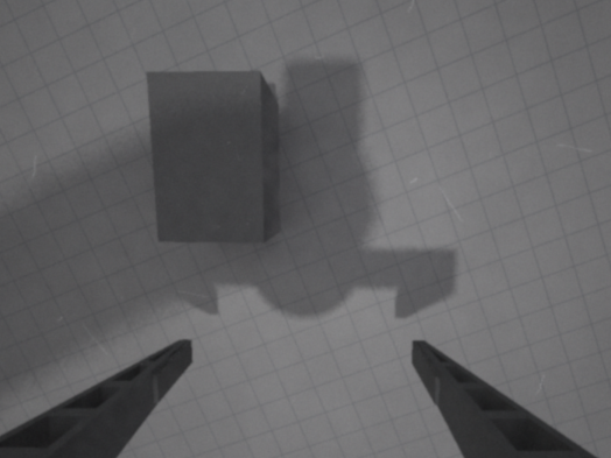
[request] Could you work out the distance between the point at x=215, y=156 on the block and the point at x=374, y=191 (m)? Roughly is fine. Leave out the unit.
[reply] 0.08
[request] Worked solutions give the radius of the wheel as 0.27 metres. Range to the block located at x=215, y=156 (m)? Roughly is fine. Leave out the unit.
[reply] 0.11
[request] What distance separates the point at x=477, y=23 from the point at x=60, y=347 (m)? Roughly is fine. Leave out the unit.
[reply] 0.3
